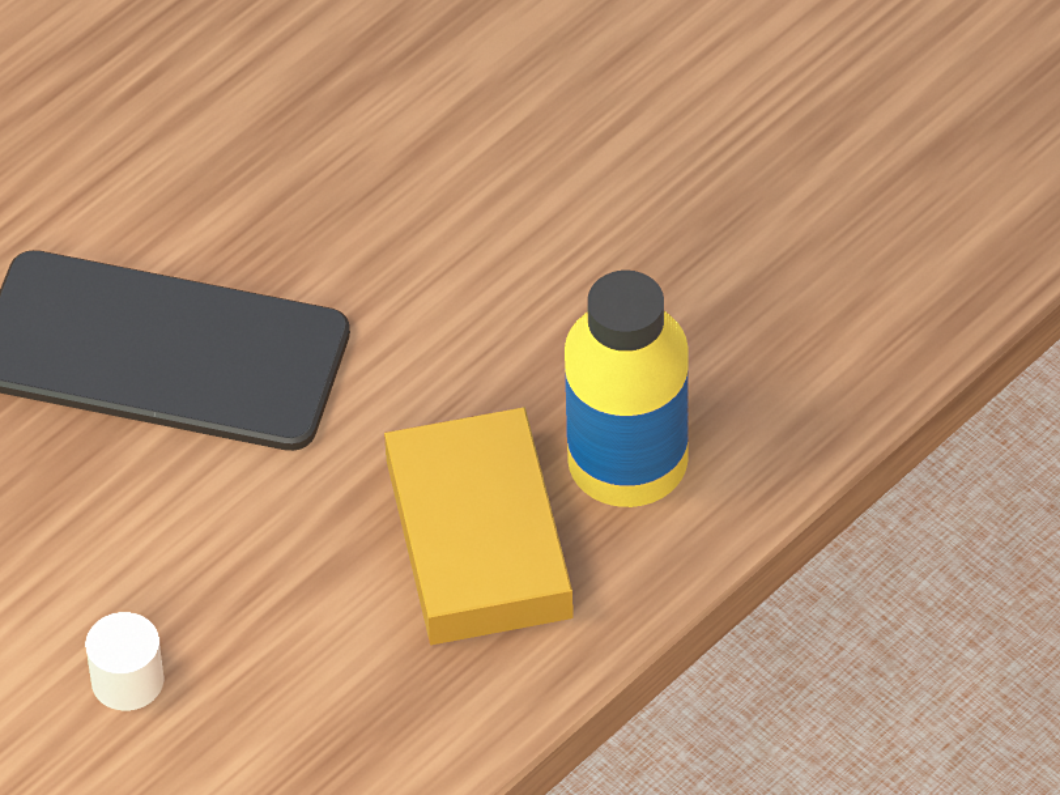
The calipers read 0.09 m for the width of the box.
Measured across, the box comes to 0.09 m.
